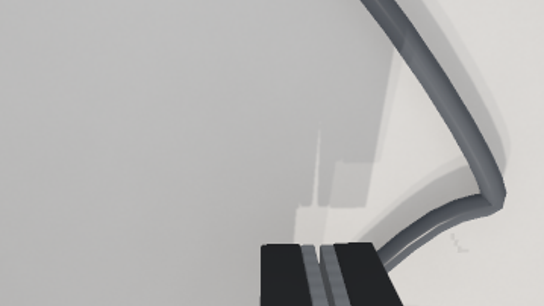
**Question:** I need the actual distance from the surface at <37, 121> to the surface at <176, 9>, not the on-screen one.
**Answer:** That's roughly 0.031 m.

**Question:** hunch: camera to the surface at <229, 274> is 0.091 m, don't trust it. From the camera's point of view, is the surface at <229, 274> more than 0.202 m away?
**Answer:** no

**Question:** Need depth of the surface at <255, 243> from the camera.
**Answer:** Estimated at 0.131 m.

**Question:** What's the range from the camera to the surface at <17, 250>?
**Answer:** 0.128 m.

